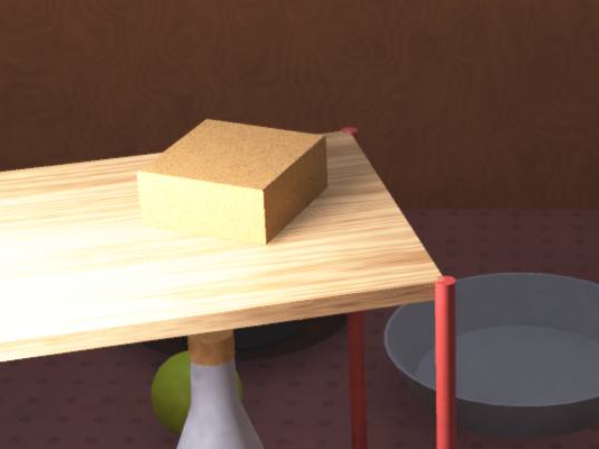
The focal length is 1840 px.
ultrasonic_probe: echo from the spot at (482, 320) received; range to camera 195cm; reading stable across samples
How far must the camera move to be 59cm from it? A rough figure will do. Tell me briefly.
That would be 136cm.
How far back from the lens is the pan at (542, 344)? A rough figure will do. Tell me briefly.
The camera sees the pan at (542, 344) at a depth of 191cm.
